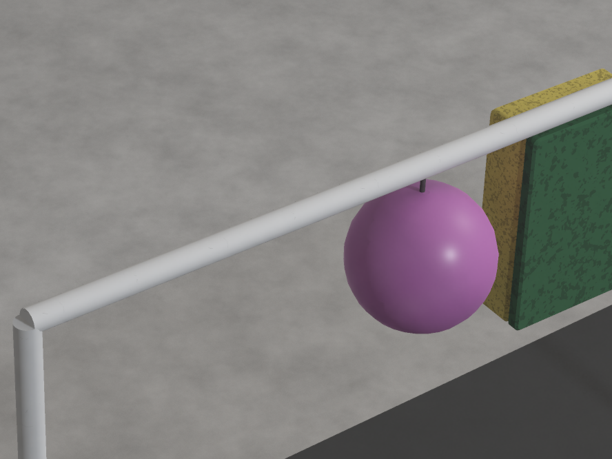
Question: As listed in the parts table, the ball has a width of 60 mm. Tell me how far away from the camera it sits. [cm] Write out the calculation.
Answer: Physical size = 6.0 cm (from the question)
Edges: (350, 288), (493, 231)
Size in pixels = sqrt((493 - 350)^2 + (288 - 231)^2) = 154 px
Focal length: about 2380 px
Depth = focal length * physical size / size in pixels = 2380 * 6.0 / 154 = 92.7 cm
